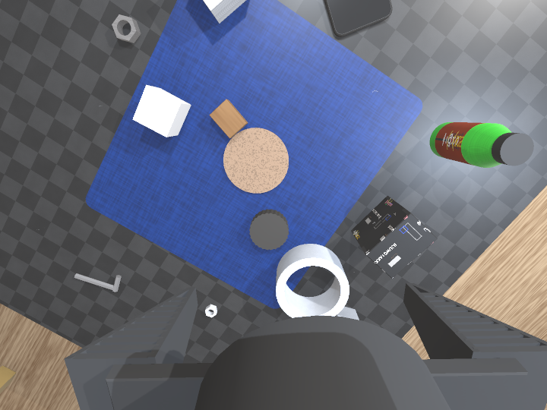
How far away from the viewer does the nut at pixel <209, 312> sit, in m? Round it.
0.49 m.
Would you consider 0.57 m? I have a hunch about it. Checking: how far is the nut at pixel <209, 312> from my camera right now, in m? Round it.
0.49 m.
